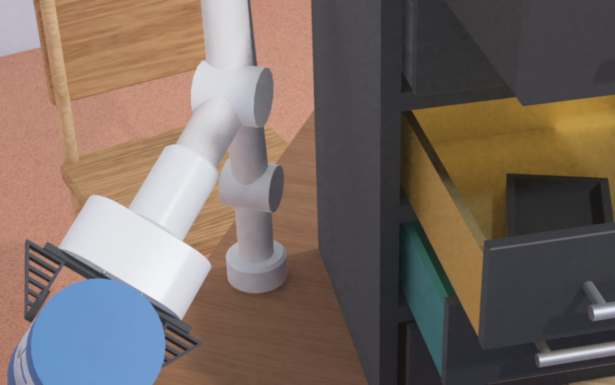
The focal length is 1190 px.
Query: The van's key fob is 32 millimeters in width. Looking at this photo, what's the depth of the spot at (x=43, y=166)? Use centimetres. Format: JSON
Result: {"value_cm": 327.1}
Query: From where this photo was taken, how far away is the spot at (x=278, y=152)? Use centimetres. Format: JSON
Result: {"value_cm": 239.3}
